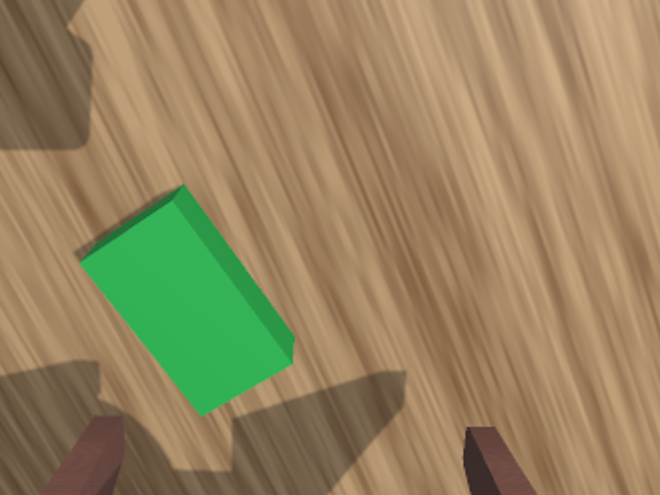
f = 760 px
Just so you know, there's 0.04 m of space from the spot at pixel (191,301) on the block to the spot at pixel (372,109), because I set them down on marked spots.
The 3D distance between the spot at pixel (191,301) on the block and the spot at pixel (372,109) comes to 0.04 m.
